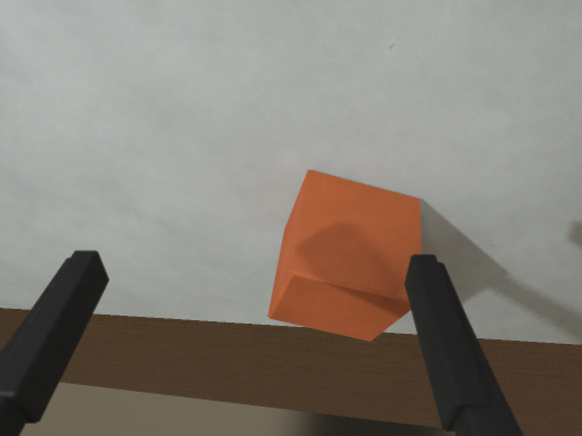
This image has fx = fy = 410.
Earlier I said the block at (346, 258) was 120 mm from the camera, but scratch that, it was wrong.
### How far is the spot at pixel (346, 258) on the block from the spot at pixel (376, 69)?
70 mm

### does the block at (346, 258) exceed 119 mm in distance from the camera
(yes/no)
Yes

